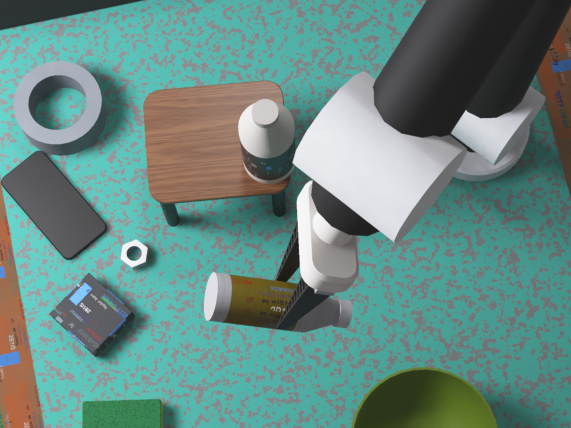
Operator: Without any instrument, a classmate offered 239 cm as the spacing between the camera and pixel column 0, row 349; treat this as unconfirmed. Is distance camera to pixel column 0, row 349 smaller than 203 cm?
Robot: No
